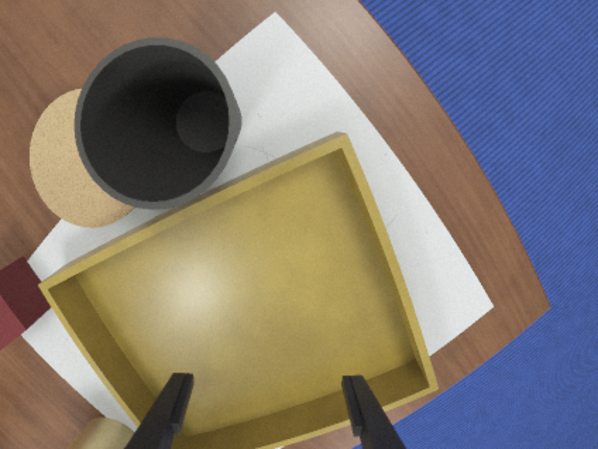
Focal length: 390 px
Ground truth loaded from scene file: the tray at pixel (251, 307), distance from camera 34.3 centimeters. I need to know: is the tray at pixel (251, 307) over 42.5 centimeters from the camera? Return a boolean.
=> False
